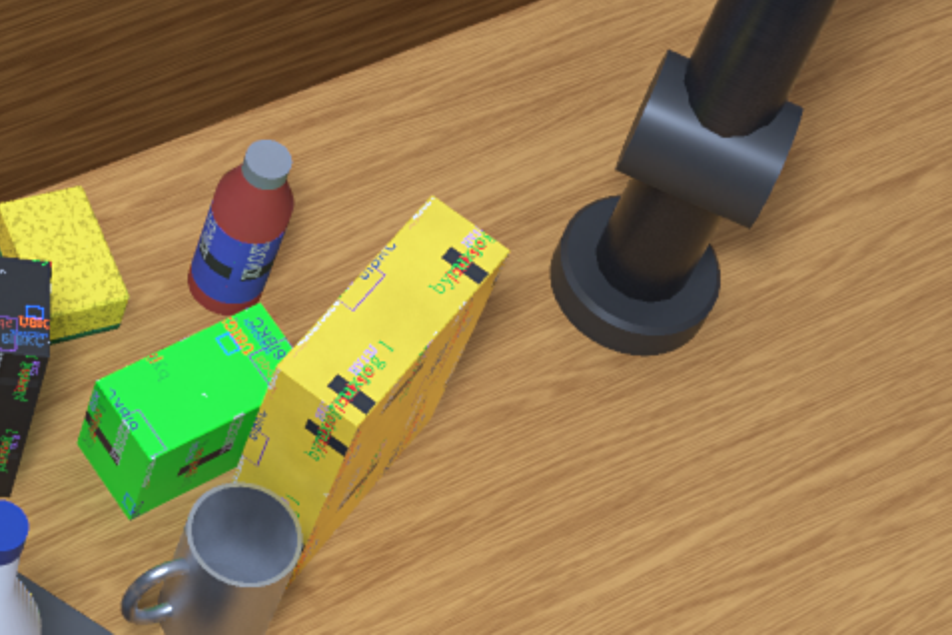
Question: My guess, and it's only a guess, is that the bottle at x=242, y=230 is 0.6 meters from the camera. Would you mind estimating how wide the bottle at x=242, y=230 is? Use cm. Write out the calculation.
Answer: Depth ≈ 207.9 cm
Opposite edges: (207, 214), (281, 239)
Size in pixels = √((281 - 207)² + (239 - 214)²) = 78 px
Focal length ≈ 3220 px
Physical size = depth · size in pixels / focal length = 207.9 · 78 / 3220 = 5.0 cm
